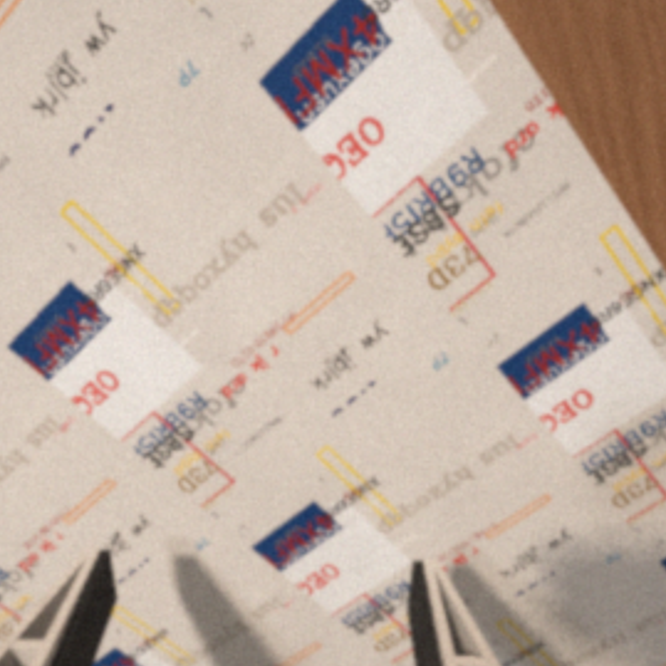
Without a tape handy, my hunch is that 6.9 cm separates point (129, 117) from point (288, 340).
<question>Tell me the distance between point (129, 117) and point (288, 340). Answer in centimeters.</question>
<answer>They're about 5.2 centimetres apart.</answer>
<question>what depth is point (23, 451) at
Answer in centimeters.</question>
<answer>It's roughly 15.1 centimetres from the lens.</answer>
